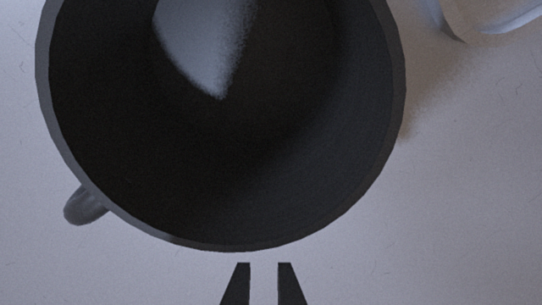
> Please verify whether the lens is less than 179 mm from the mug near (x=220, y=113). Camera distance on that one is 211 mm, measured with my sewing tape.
nope
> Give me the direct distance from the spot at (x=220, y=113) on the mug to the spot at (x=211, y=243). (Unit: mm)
Straight line: 101 mm.
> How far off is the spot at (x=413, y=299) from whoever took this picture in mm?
The depth is 294 mm.
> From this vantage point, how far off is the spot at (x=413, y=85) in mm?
210 mm.
